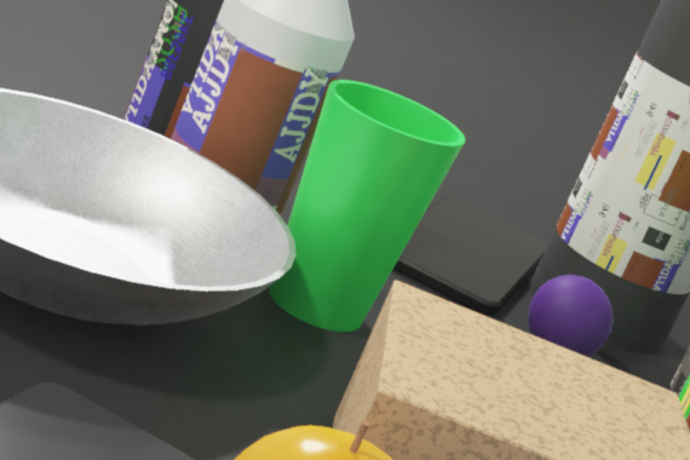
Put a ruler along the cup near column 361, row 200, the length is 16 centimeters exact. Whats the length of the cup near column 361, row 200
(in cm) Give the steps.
Actual size ≈ 16.0 cm (your figure)
So the length is 16.0 cm.
